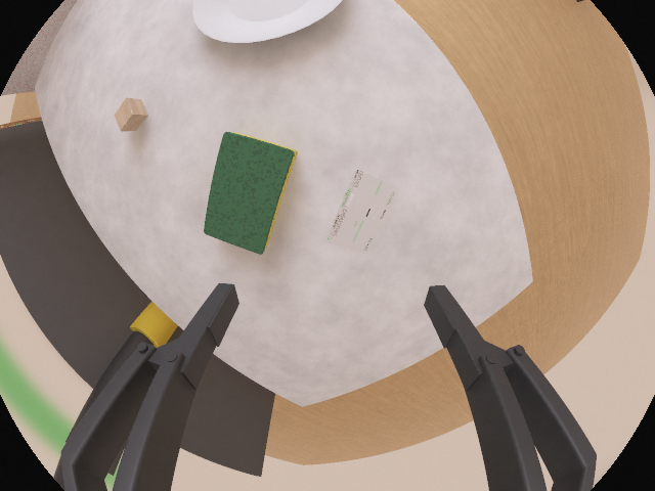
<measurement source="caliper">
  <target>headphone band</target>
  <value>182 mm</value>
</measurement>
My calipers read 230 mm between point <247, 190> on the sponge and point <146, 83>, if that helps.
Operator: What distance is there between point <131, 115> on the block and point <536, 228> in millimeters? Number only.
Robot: 1855
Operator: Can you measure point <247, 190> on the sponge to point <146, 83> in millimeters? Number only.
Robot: 230
